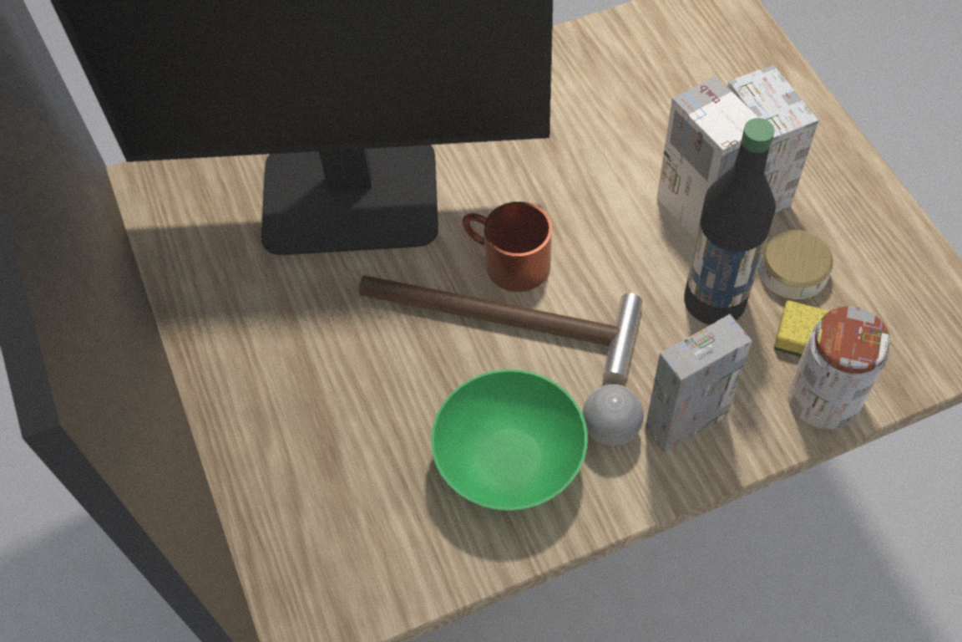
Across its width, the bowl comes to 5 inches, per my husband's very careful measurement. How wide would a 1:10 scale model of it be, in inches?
0.5
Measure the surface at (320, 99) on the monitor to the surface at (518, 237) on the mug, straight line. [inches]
9
